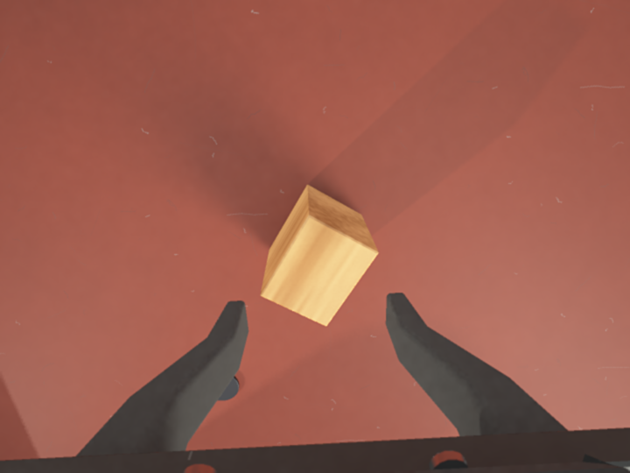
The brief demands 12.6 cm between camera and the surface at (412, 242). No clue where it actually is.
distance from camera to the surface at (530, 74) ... 13.7 cm
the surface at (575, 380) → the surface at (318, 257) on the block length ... 17.8 cm
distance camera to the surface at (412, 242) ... 16.3 cm
